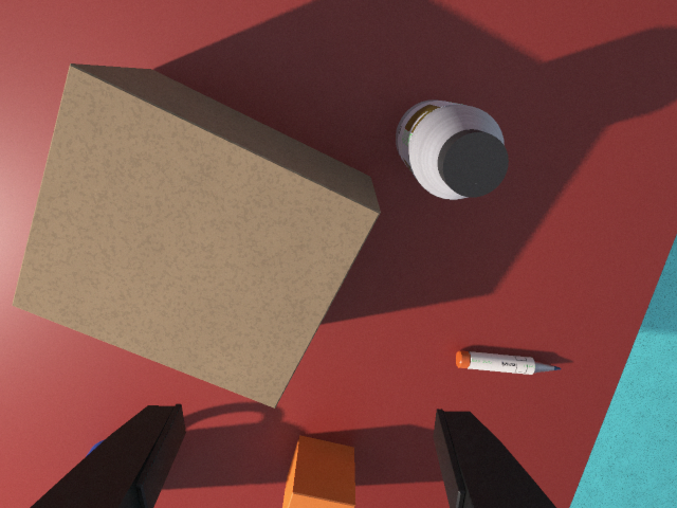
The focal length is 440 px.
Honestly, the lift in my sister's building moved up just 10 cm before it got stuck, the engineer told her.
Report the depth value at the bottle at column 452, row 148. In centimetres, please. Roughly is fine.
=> About 20 cm
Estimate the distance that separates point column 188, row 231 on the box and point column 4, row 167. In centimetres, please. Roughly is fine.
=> About 19 cm
